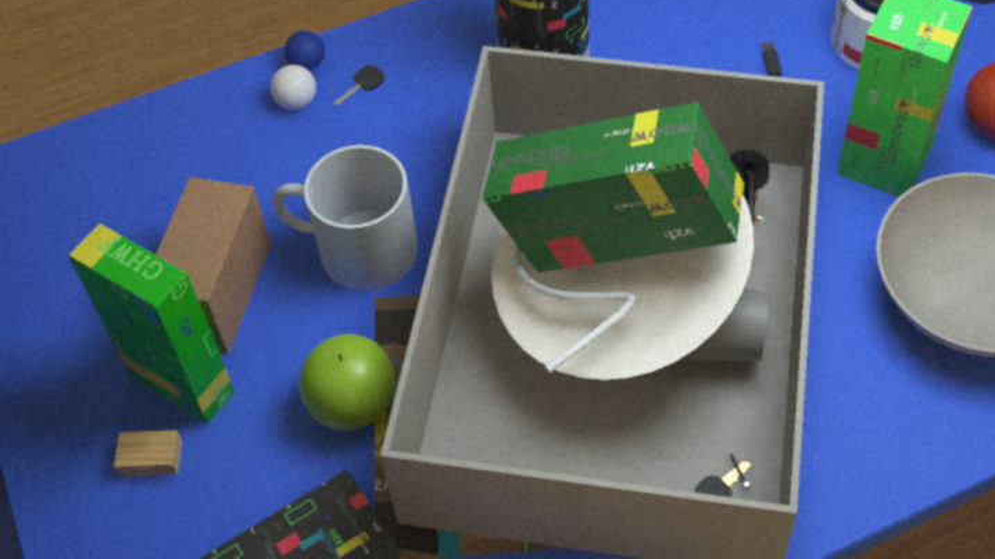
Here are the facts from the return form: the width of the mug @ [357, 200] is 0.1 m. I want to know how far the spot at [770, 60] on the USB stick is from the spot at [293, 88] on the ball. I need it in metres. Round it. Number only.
0.5
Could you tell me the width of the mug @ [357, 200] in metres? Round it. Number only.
0.1
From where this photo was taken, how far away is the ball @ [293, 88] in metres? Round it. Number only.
1.5
